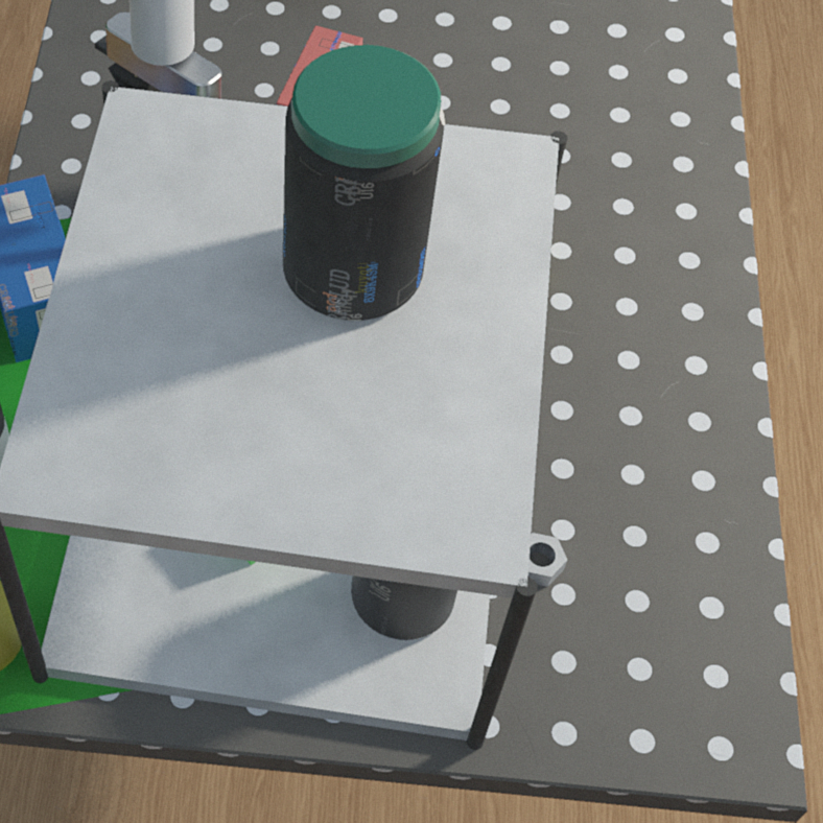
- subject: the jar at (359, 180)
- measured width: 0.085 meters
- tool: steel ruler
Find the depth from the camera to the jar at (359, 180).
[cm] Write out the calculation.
Physical span = 8.5 cm (given)
Edges: (284, 179), (436, 185)
Apparent span = sqrt((436 - 284)^2 + (185 - 179)^2) = 152 px
Focal length ≈ 1520 px
Distance = focal length * physical span / apparent span = 1520 * 8.5 / 152 = 85.0 cm
